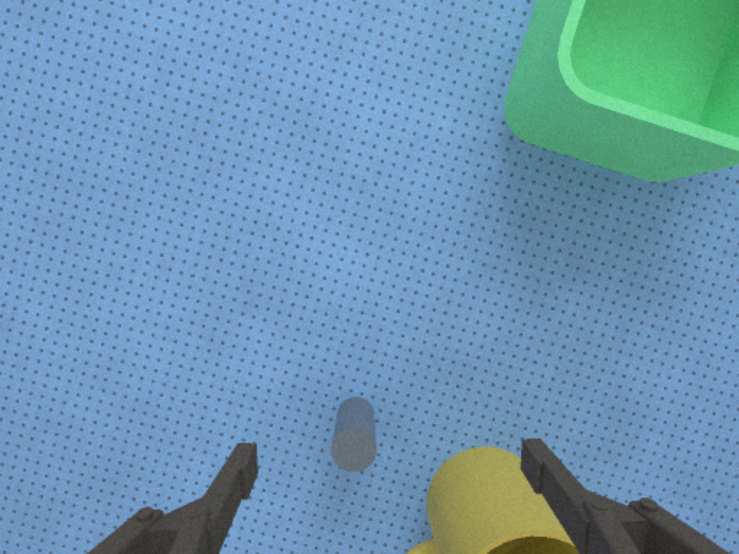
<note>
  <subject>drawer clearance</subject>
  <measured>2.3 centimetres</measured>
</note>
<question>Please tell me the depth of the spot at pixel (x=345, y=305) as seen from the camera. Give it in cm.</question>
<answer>about 28.9 centimetres</answer>
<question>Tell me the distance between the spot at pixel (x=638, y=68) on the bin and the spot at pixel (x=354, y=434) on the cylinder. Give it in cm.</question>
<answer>about 30.4 centimetres</answer>
